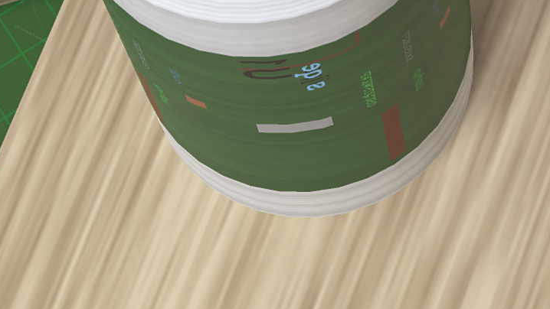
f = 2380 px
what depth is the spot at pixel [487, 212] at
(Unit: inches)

16.7 inches

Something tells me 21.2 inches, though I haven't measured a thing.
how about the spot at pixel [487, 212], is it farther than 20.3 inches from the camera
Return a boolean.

false

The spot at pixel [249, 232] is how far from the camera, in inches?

16.8 inches

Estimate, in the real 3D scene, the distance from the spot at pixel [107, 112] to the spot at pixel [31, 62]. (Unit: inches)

12.2 inches

